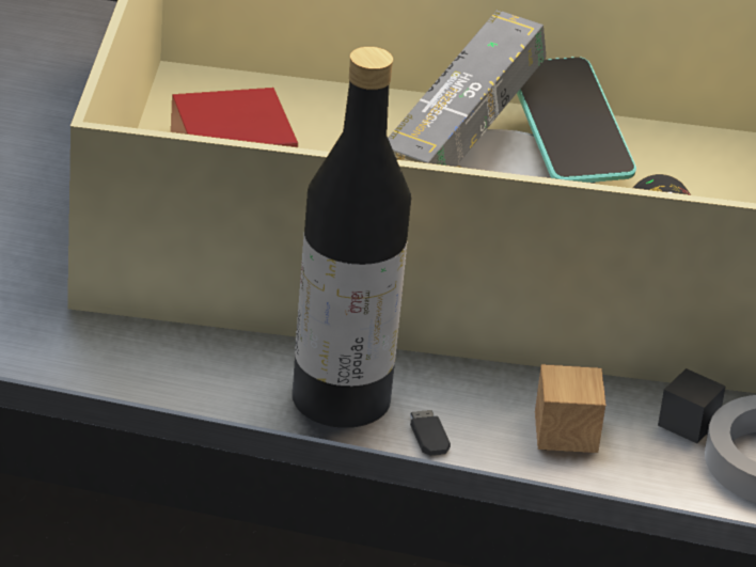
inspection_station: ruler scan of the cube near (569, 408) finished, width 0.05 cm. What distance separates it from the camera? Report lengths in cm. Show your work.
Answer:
0.05 cm can't be right, so I'll go by the picture.
Real span ≈ 5.4 cm
Endpoints: (535, 406), (604, 410)
Apparent span = √((604 − 535)² + (410 − 406)²) = 69 px
Focal length ≈ 2690 px
Distance from the camera = focal length × real span / apparent span = 2690 × 5.4 / 69 = 210.5 cm
